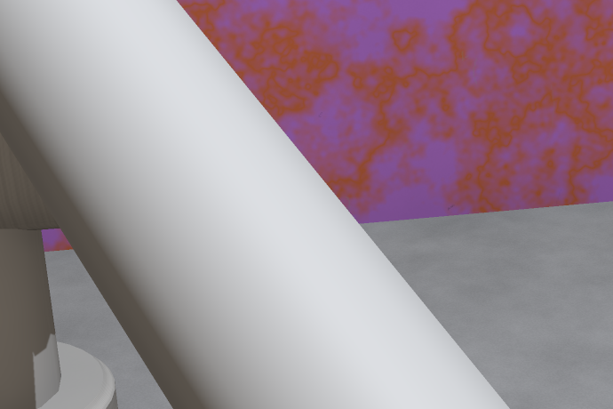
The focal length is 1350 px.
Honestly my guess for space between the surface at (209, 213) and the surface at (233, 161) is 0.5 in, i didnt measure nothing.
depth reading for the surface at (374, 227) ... 28.6 in
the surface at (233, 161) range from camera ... 11 in
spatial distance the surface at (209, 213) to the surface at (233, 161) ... 0.6 in
